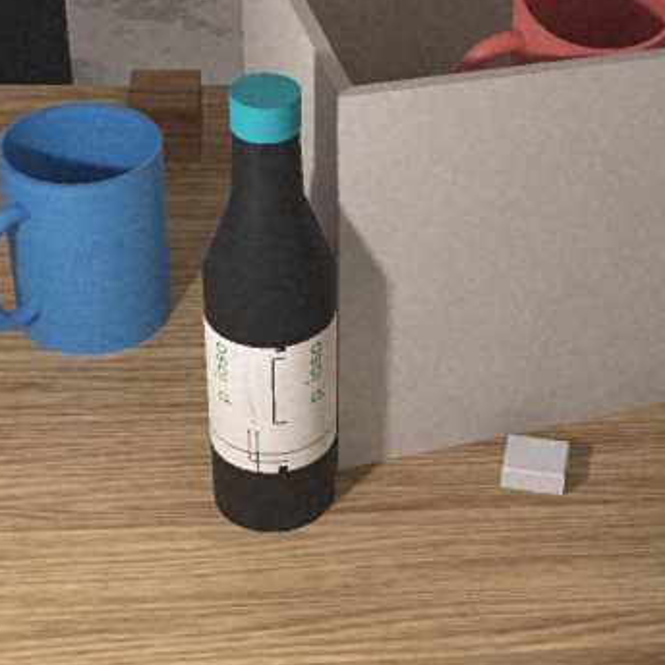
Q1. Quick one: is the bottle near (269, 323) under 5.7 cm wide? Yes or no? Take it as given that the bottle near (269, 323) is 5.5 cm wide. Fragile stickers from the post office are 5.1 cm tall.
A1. yes

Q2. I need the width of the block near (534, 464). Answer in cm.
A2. 2.9

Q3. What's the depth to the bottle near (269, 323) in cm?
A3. 71.2

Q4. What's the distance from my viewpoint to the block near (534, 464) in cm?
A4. 81.4

